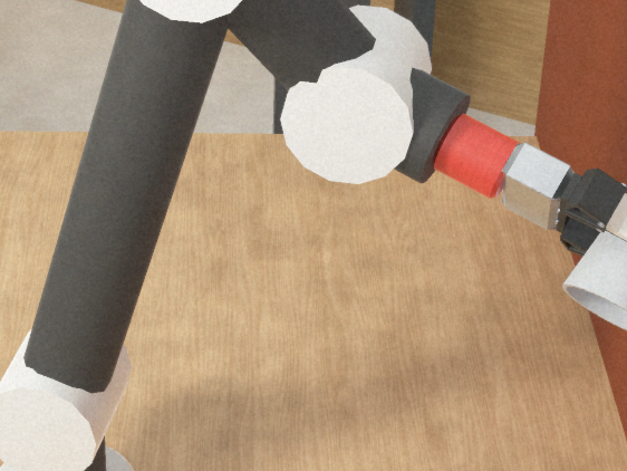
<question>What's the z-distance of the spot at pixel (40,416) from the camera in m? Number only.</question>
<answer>1.266</answer>
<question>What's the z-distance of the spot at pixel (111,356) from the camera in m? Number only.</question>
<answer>1.266</answer>
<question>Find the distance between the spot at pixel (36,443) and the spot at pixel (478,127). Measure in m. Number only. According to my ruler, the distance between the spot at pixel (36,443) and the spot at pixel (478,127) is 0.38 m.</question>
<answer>0.38</answer>
